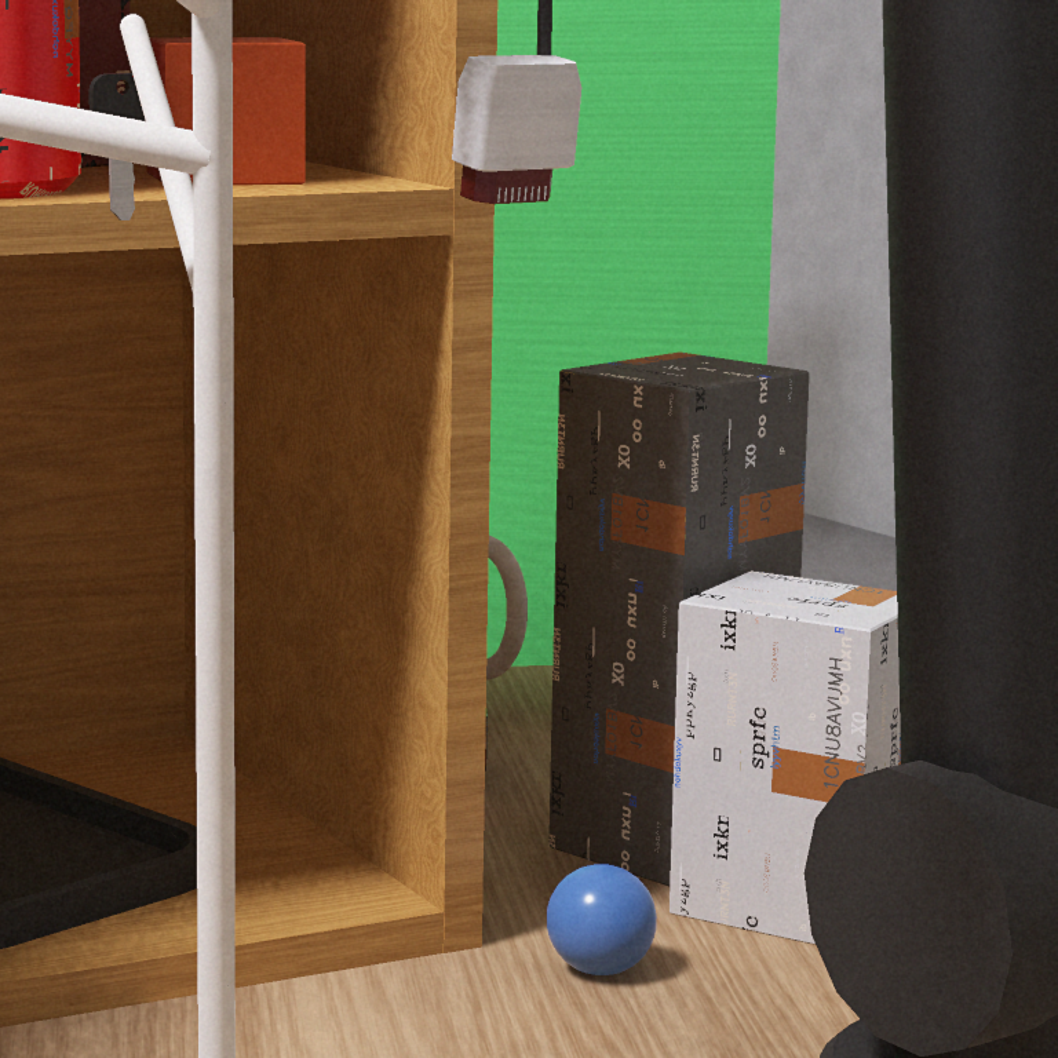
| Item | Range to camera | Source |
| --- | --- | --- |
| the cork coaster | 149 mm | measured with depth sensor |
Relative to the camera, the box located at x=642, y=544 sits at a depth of 1088 mm.
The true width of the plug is 31 mm.
